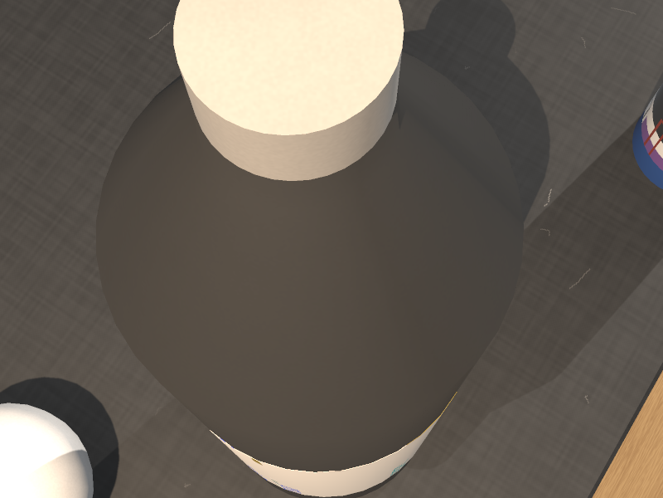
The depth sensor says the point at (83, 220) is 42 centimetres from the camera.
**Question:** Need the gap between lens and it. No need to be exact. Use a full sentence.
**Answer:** The point at (83, 220) has a depth from the camera of 42 centimetres.

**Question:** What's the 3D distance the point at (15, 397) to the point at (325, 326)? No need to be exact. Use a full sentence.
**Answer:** In the real scene, the point at (15, 397) and the point at (325, 326) are separated by 28 centimetres, point to point.

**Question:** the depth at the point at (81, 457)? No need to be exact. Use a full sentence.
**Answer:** The depth of the point at (81, 457) is 35 centimetres.

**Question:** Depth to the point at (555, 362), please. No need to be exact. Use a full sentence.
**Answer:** Seen from the camera, the point at (555, 362) lies at a depth of 40 centimetres.

